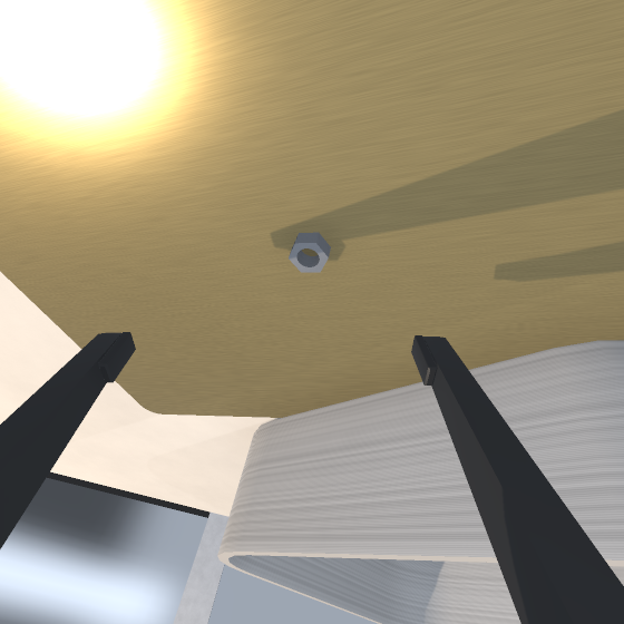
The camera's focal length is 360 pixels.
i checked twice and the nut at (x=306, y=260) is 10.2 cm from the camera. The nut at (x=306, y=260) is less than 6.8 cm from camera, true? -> no
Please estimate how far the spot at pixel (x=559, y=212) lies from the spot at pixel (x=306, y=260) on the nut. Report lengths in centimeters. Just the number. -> 6.3
